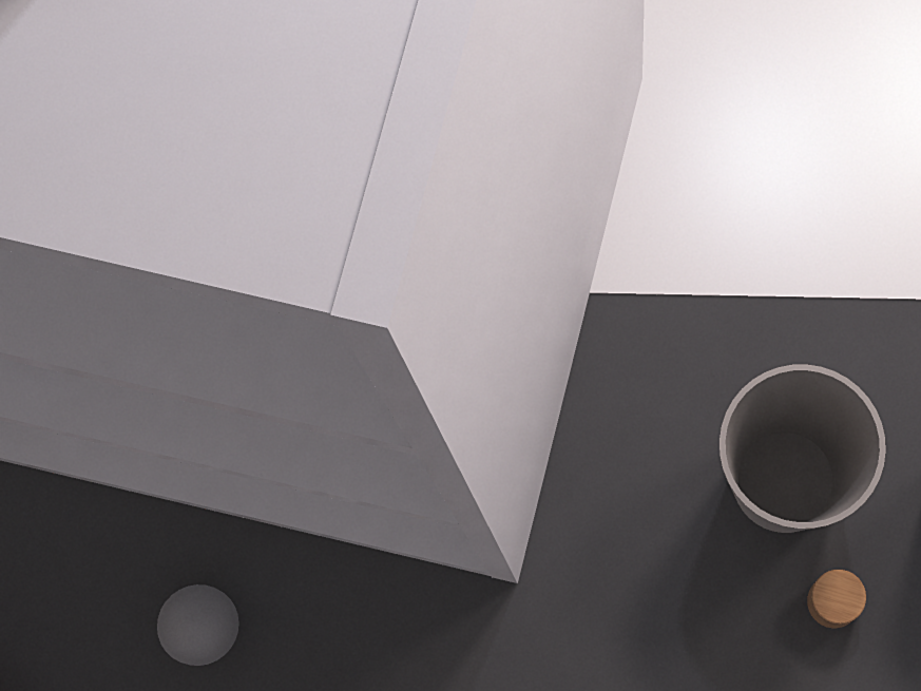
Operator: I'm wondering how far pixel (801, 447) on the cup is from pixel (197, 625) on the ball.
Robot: Around 34 centimetres
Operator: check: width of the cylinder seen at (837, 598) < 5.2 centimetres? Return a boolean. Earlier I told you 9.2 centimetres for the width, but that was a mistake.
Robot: True
